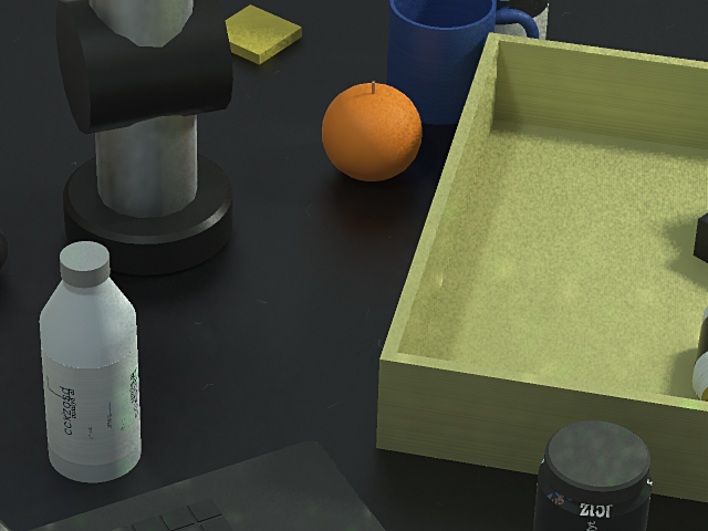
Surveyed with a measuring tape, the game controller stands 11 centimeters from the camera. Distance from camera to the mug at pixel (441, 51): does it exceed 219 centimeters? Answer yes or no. no
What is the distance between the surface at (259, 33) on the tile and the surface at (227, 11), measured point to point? 6 centimeters
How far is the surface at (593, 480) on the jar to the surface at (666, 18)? 71 centimeters
